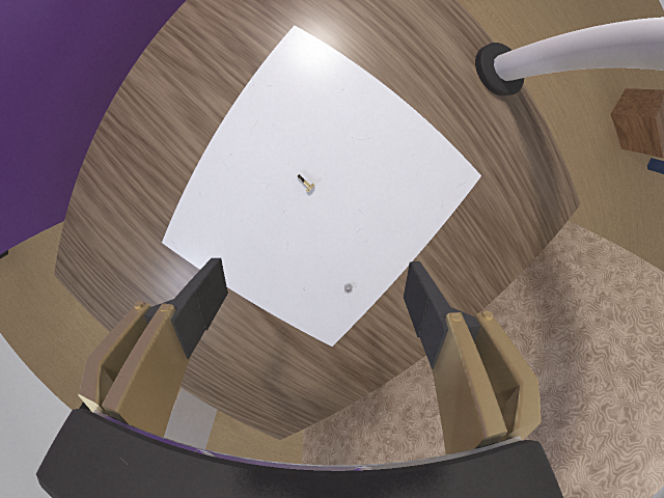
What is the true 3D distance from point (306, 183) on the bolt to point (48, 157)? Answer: 24.2 inches
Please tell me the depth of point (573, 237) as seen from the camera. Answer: 18 inches
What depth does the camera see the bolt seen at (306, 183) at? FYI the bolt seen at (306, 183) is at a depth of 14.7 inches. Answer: 14.7 inches
